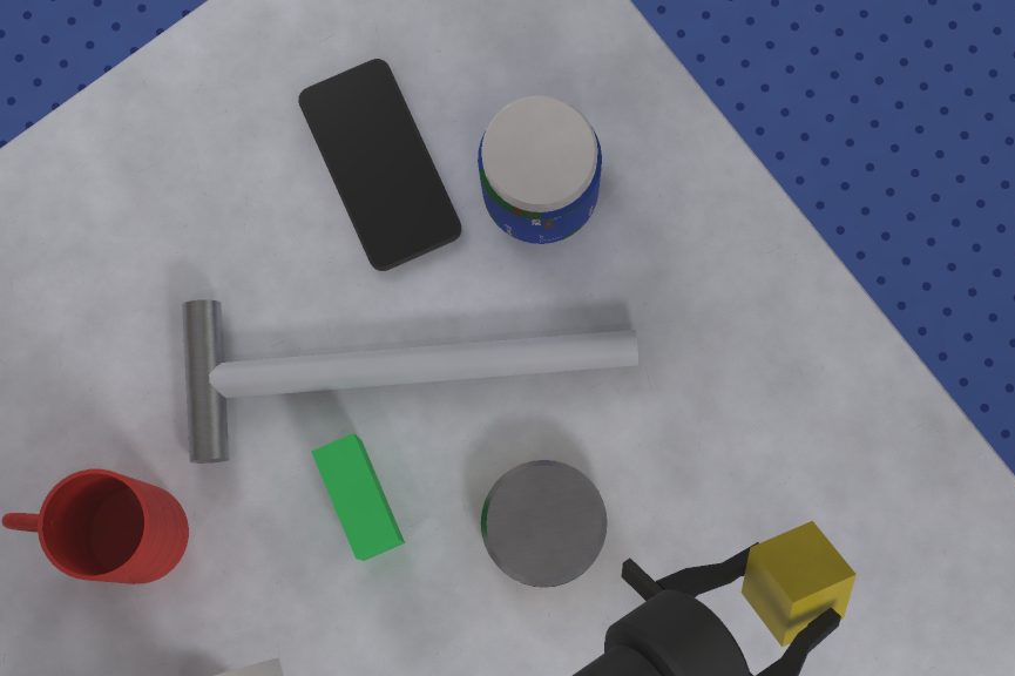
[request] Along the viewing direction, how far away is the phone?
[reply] The phone sits 115.8 centimetres from the camera.
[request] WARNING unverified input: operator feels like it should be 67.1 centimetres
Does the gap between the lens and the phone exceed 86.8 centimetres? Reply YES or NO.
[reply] YES
